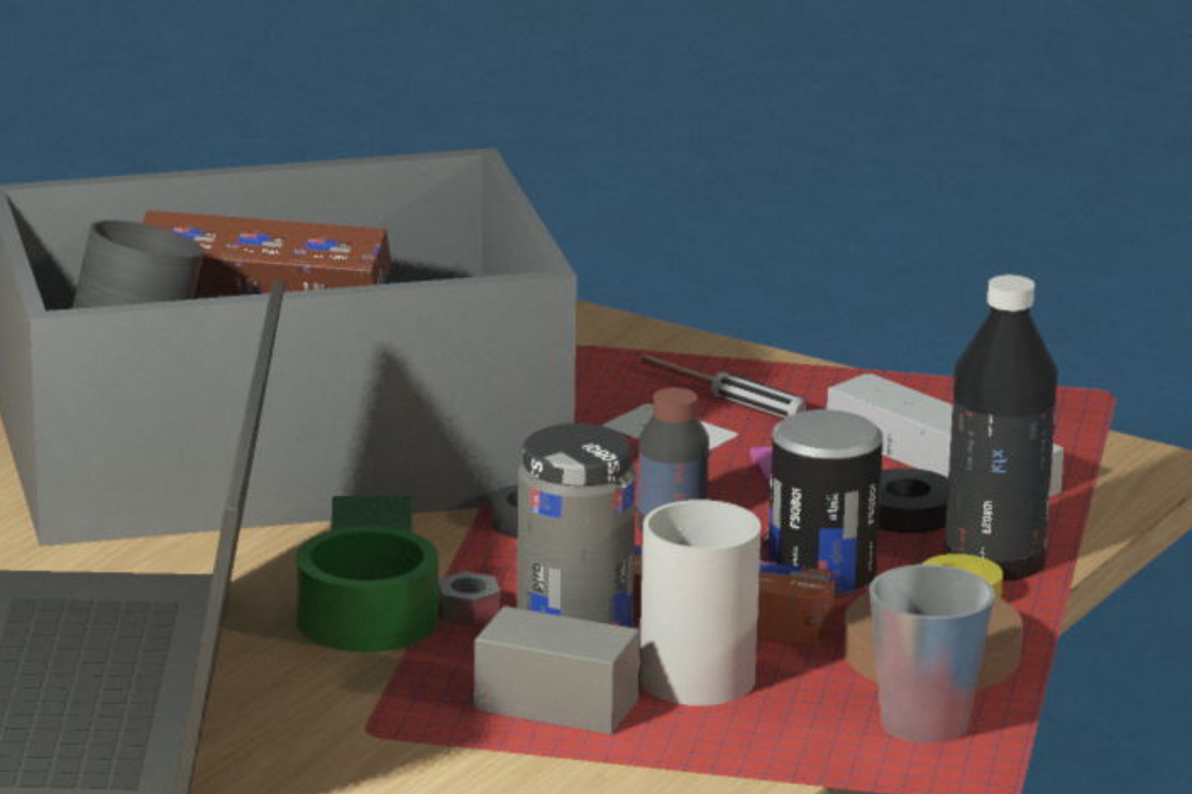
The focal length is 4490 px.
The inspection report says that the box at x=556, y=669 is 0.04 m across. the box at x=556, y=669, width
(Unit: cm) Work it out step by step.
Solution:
Physical span ~ 4.0 cm (your figure)
No estimate is needed, so the answer is 4.0 cm.
